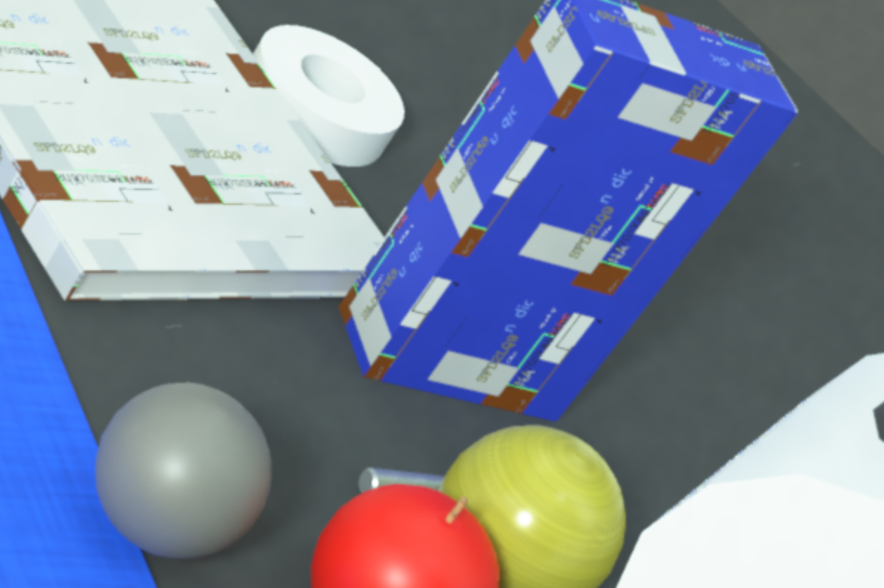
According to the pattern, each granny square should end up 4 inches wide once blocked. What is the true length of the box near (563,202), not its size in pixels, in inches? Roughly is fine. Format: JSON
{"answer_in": 7}
